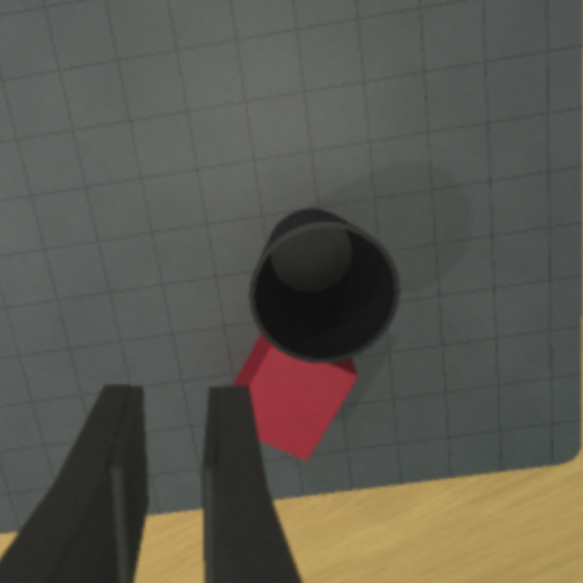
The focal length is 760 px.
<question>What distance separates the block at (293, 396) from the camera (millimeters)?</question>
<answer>Approx. 488 mm.</answer>
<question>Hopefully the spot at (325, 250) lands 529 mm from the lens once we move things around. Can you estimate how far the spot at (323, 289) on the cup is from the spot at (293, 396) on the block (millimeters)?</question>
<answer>Approx. 75 mm.</answer>
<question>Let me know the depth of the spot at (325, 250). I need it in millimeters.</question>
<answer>Approx. 504 mm.</answer>
